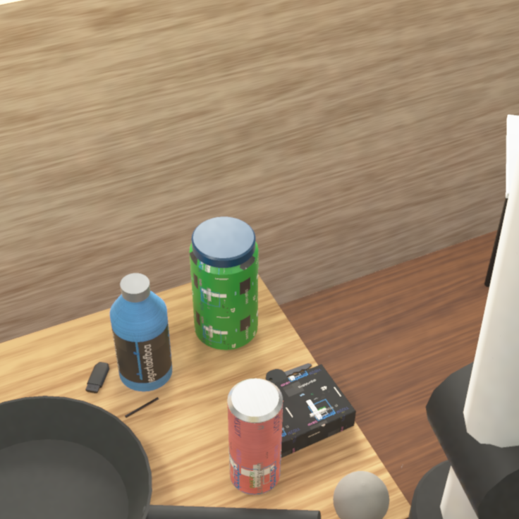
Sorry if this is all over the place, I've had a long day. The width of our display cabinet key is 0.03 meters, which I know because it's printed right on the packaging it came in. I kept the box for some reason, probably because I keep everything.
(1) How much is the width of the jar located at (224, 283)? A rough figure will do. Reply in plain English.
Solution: I'd put it at 0.07 meters.
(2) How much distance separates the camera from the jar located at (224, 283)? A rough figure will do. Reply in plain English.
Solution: Depth: 1.06 meters.
